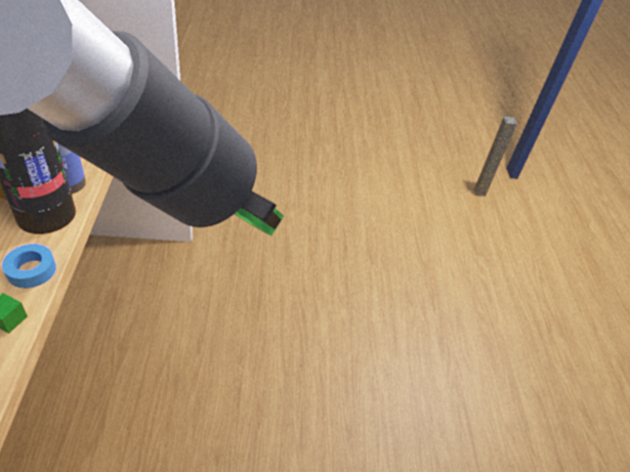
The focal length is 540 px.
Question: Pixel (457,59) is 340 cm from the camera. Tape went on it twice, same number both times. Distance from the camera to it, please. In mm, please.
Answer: According to the information above, 3400 millimetres.

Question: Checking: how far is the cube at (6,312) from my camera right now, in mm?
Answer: Depth: 759 millimetres.

